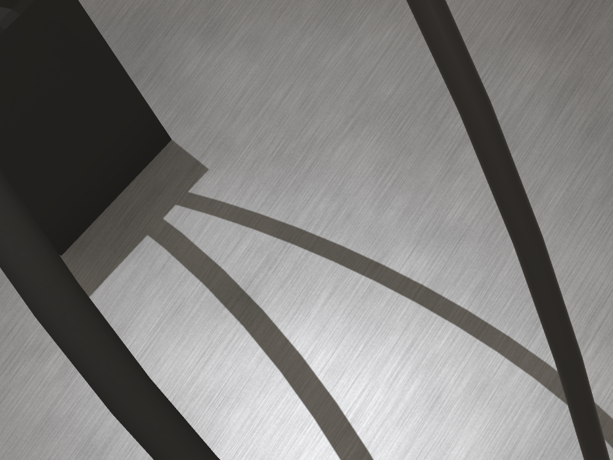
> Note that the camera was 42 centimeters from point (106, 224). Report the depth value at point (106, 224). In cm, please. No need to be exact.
42 centimeters
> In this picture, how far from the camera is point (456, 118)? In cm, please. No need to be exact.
around 41 centimeters
